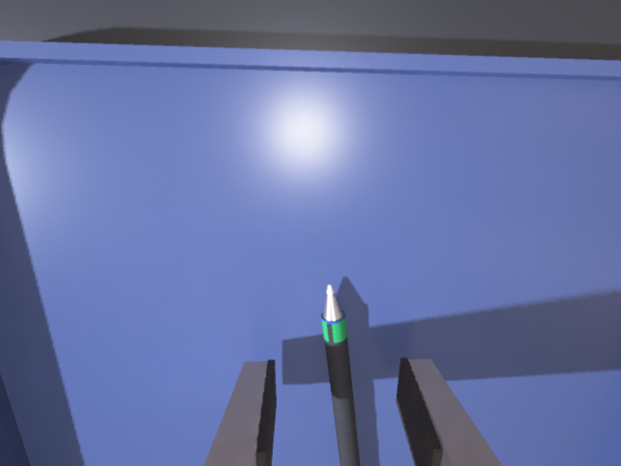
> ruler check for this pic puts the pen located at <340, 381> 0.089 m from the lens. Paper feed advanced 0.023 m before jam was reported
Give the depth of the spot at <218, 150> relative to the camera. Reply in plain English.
0.075 m.
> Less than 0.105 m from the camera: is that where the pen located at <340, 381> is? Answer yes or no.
yes
